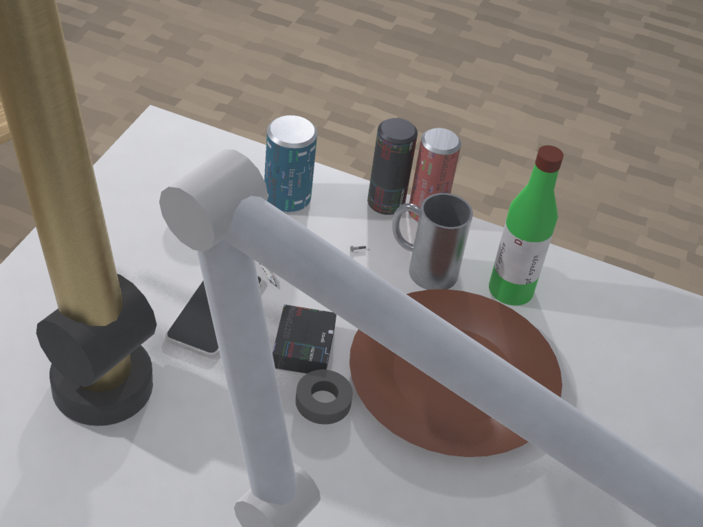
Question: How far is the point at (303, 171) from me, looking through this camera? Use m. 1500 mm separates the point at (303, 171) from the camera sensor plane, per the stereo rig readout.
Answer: 1.5m

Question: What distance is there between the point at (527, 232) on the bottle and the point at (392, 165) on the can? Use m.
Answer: 0.225m

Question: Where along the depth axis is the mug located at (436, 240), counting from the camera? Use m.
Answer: 1.41m

